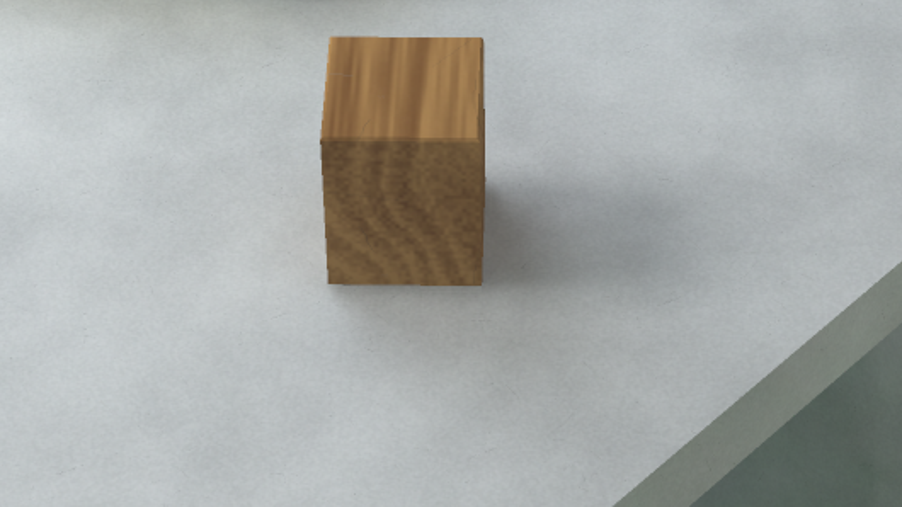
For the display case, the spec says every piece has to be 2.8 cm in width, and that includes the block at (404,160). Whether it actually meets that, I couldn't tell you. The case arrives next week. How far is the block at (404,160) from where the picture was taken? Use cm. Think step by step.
Actual size ≈ 2.9 cm
Opposite edges: (322, 161), (484, 161)
Apparent size = 484 - 322 = 162 px
Focal length ≈ 3440 px
Distance from the camera = focal length × actual size / apparent size = 3440 × 2.9 / 162 = 61.6 cm
